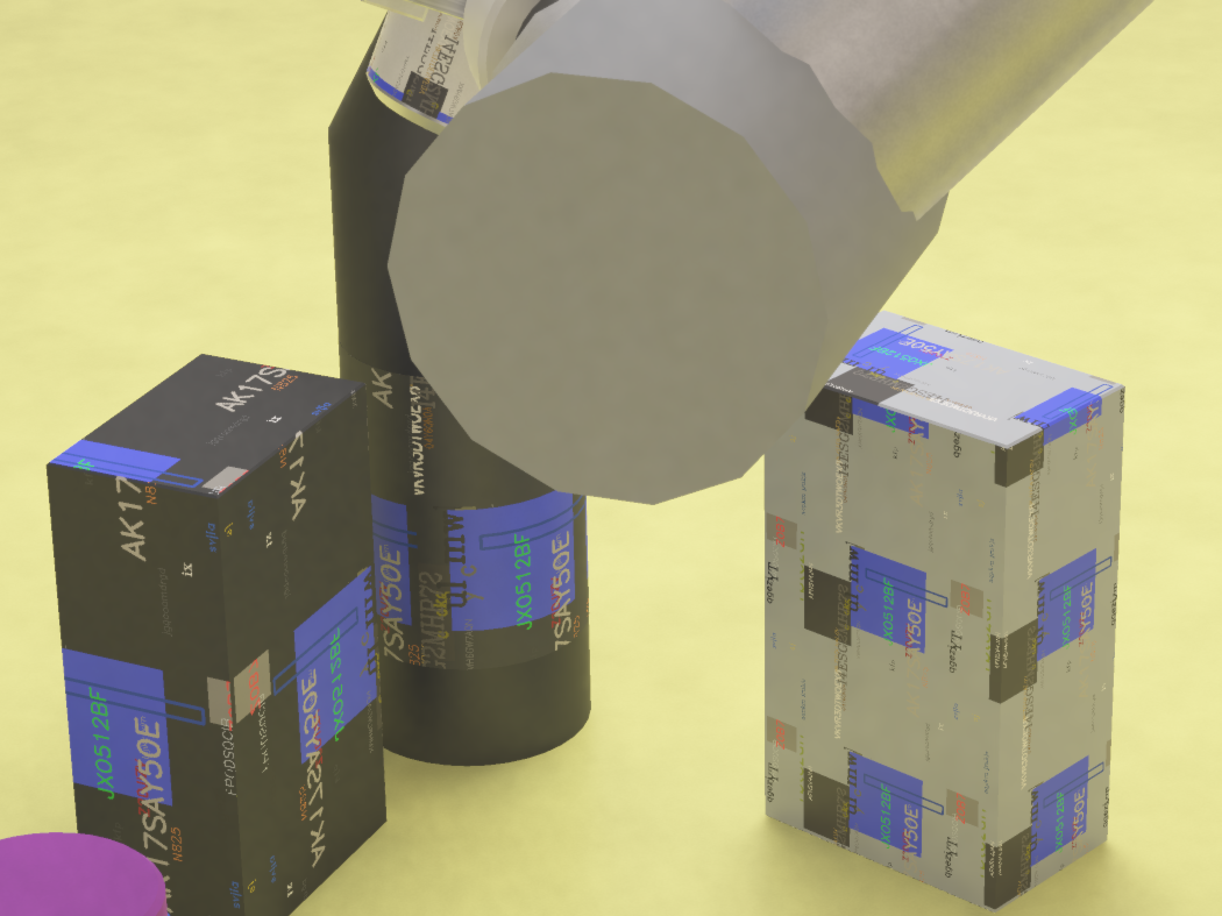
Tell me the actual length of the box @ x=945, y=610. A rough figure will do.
19 centimetres.
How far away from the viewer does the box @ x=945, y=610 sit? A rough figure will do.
132 centimetres.
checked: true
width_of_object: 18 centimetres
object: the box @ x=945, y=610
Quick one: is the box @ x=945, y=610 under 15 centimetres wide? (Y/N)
N.
